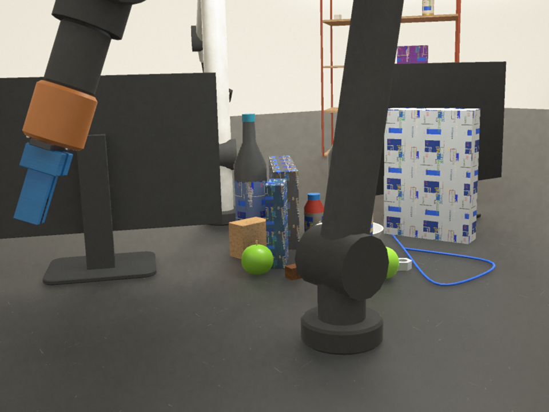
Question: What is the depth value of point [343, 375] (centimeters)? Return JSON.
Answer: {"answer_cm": 85.9}

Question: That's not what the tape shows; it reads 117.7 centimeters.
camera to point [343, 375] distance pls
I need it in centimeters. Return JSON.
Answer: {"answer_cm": 117.7}

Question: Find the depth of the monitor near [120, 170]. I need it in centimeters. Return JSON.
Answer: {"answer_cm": 182.1}

